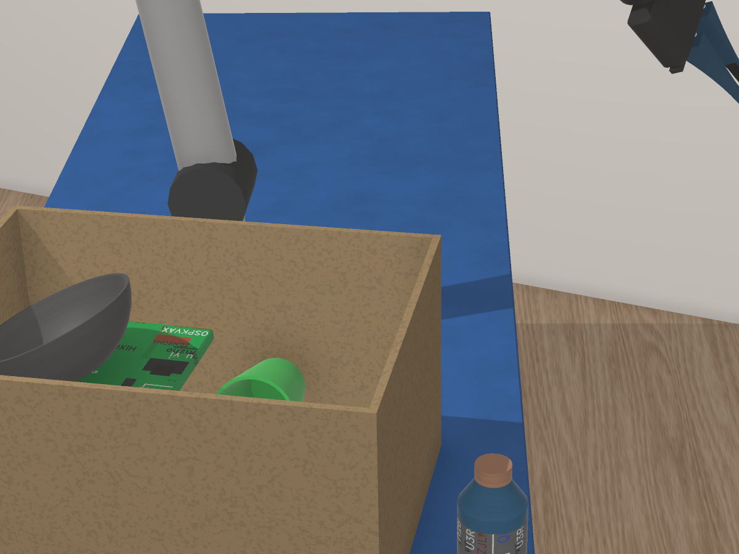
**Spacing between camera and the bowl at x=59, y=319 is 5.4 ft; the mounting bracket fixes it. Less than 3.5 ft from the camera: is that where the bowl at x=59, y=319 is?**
no

